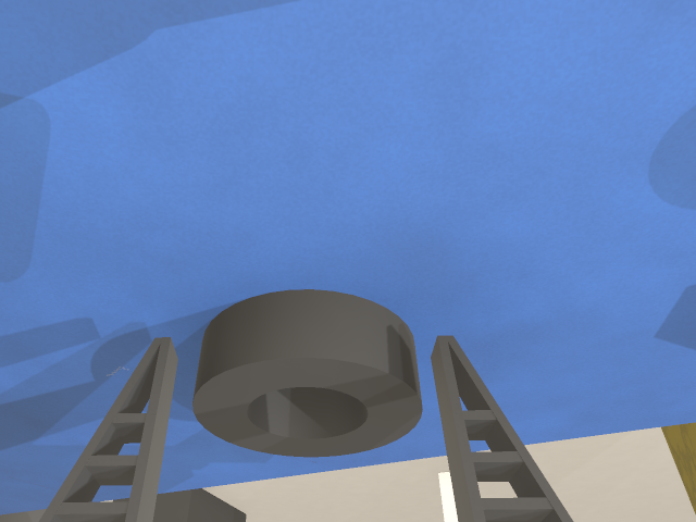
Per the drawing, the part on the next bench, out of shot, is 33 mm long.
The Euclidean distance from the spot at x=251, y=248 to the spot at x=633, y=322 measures 101 mm.
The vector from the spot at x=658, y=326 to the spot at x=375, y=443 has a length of 82 mm.
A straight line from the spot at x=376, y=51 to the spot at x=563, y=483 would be 2861 mm long.
